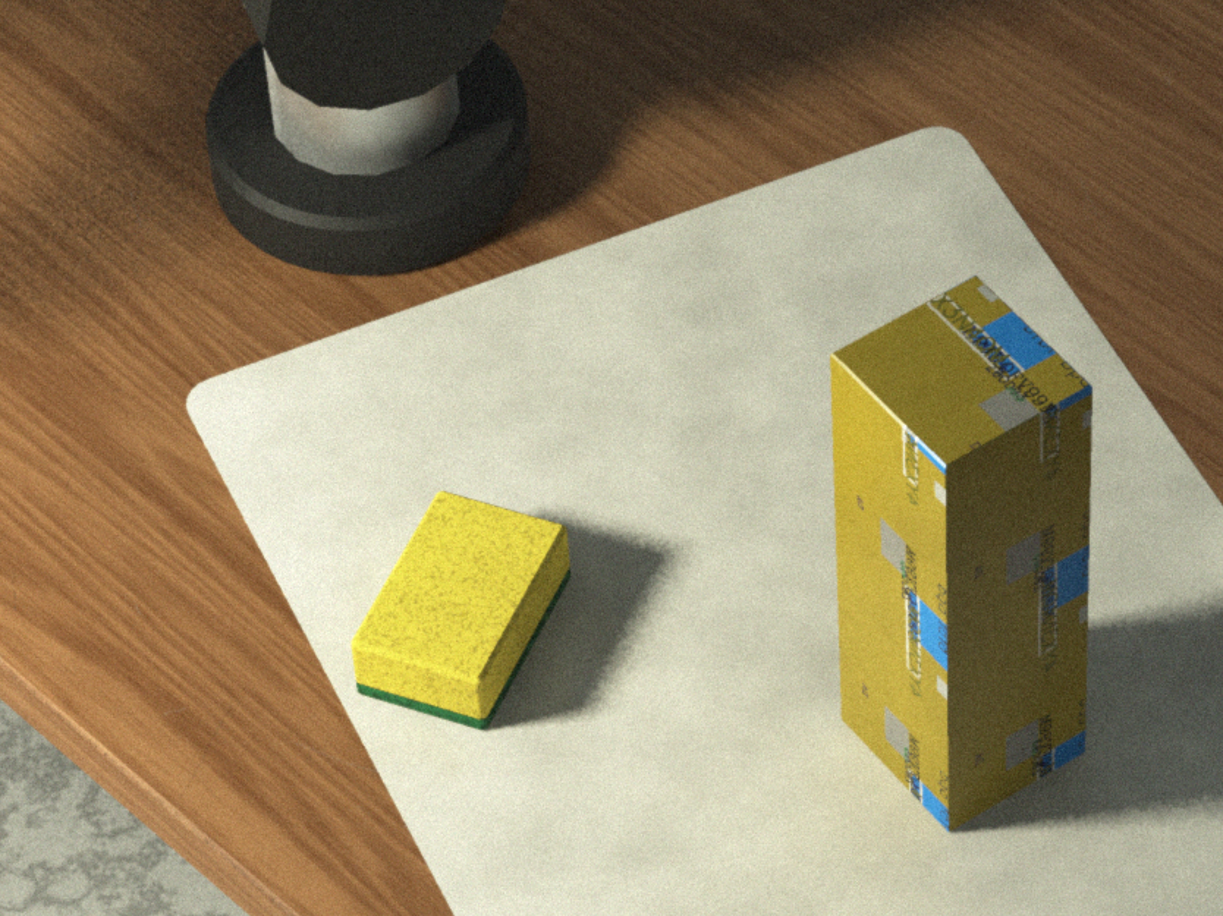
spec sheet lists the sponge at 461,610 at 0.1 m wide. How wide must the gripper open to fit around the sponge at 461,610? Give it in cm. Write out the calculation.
Real size ≈ 10.0 cm (as stated)
Answer: 10.0 cm
